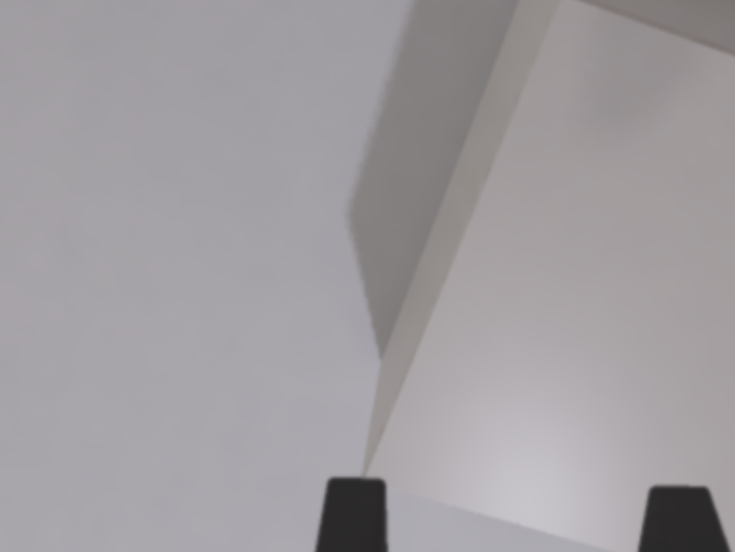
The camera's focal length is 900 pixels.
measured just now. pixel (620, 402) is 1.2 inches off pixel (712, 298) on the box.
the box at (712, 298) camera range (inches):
6.8
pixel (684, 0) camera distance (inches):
6.7
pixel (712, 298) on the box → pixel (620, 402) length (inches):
1.2
